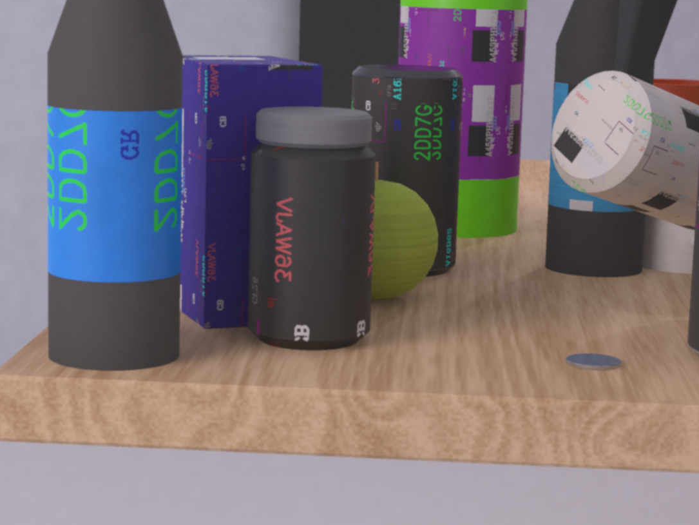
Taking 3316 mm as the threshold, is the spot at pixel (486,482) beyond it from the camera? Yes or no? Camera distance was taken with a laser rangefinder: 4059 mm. yes
